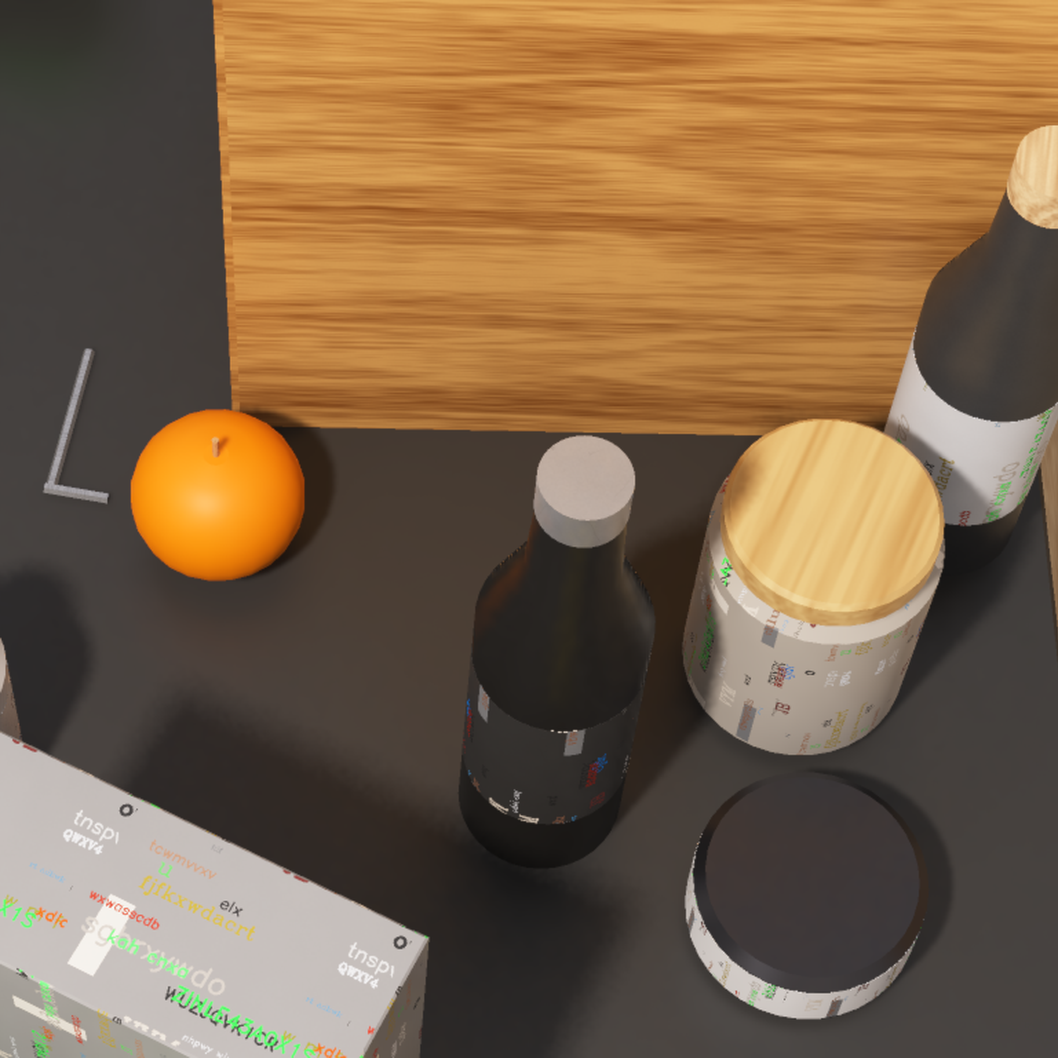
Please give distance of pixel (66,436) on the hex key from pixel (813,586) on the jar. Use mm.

They're about 315 mm apart.

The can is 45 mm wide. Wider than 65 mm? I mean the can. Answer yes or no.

no

